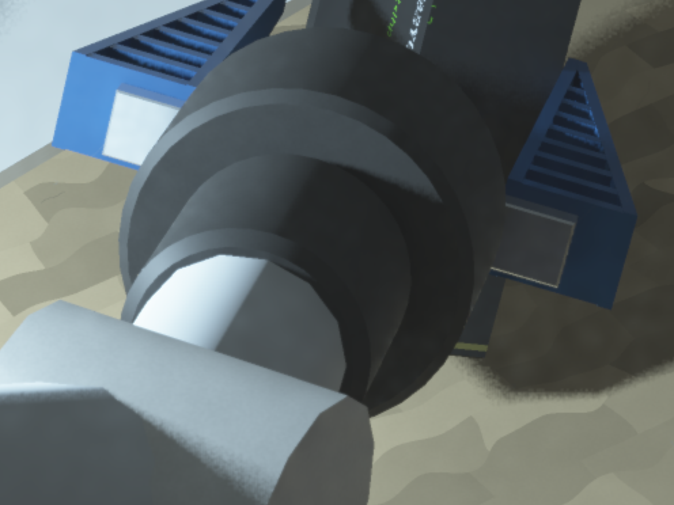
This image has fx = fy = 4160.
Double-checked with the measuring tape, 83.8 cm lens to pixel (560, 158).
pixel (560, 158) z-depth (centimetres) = 83.8
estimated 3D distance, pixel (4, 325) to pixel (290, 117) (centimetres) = 21.3
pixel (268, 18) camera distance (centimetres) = 89.5
